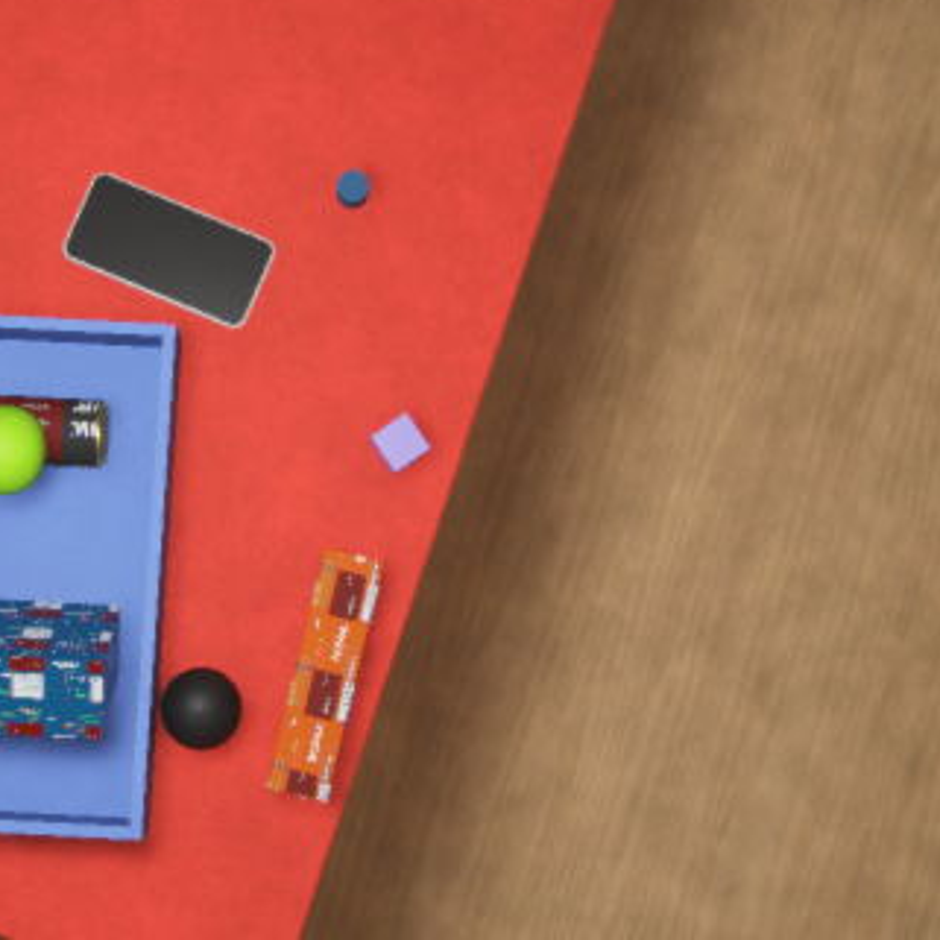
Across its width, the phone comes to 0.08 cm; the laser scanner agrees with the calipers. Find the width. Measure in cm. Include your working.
0.08 cm can't be right, so I'll go by the picture.
Distance ~ 171.9 cm
Endpoints: (150, 294), (186, 207)
Size in pixels = sqrt((186 - 150)**2 + (294 - 207)**2) = 94 px
Focal length ~ 2150 px
Real size = distance * size in pixels / focal length = 171.9 * 94 / 2150 = 7.5 cm
